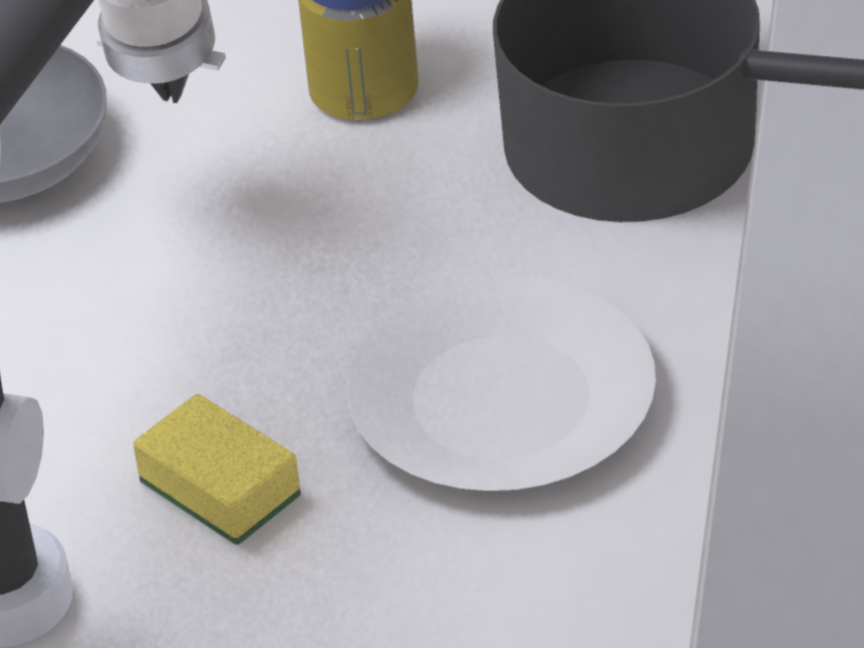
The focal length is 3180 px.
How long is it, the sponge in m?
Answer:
0.11 m
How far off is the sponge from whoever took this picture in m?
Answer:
2.18 m
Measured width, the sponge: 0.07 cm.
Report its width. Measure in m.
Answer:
I think there's been a mix-up: it looks like 0.07 m, not 0.07 cm.
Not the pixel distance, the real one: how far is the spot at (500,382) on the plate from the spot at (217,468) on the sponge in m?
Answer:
0.23 m
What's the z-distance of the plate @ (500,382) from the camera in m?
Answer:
2.27 m
